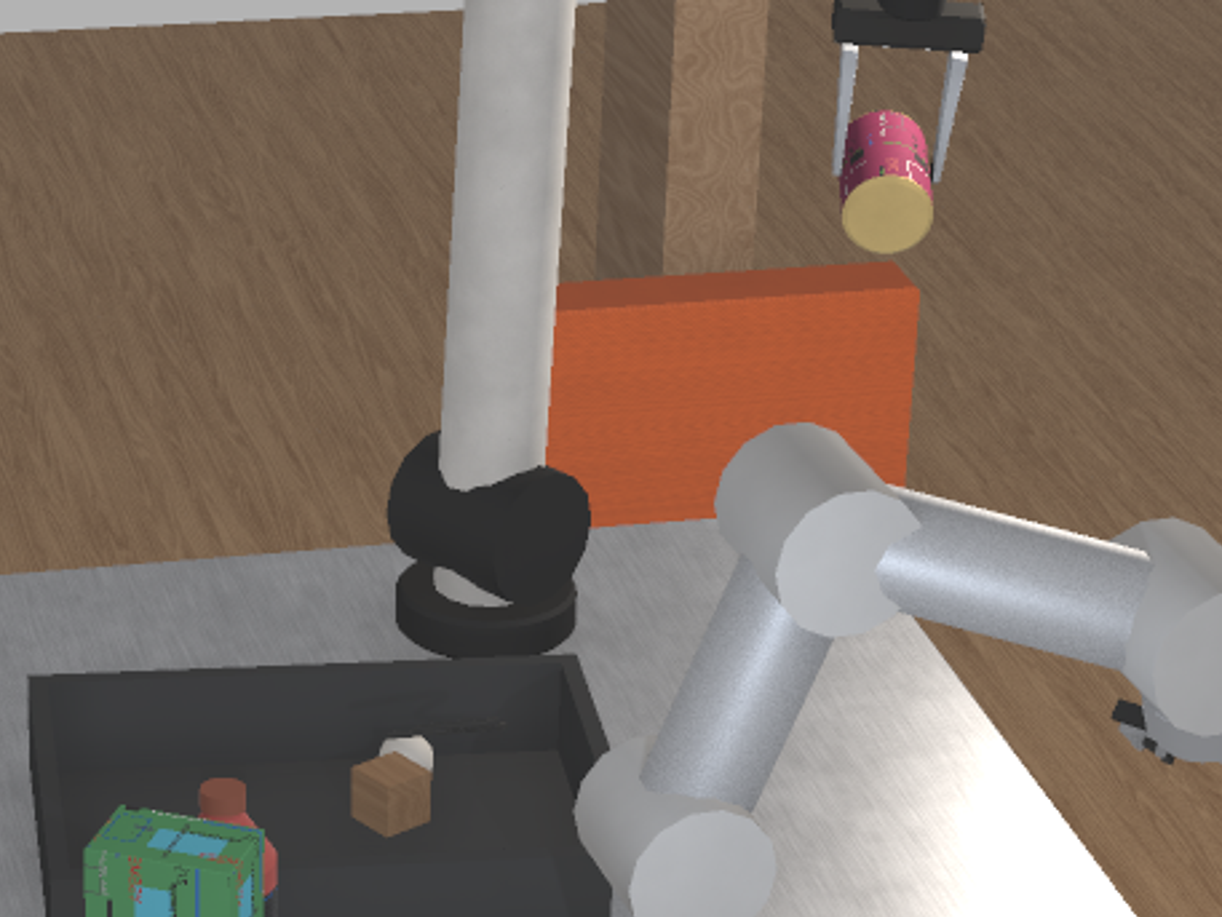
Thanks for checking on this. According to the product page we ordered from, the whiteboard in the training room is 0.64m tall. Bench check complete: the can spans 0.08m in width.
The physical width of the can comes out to 0.08m.
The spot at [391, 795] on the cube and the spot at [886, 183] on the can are 0.86m apart.
